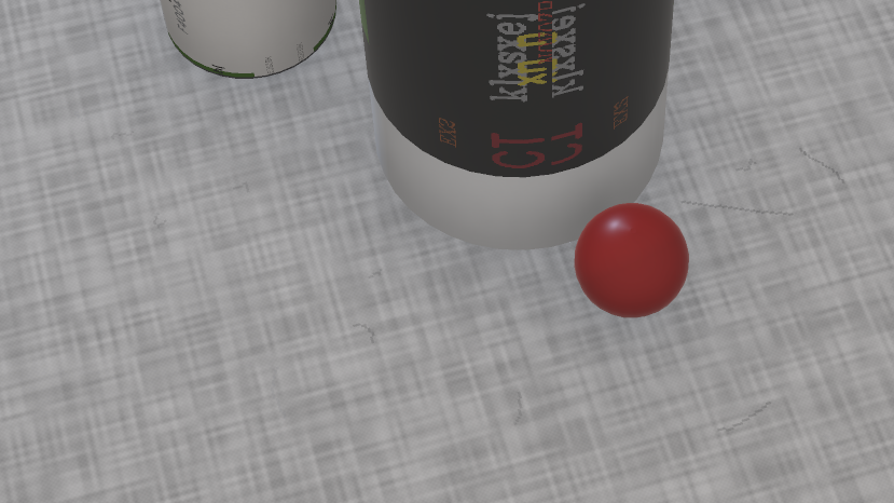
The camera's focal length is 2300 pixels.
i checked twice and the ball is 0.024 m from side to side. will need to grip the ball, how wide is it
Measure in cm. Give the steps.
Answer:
Physical span ≈ 2.4 cm (your figure)
Answer: 2.4 cm
